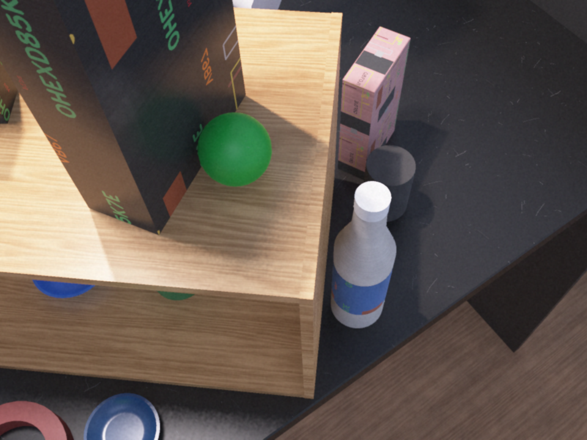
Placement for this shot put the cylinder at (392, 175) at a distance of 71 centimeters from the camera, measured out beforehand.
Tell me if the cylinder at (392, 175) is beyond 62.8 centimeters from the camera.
yep

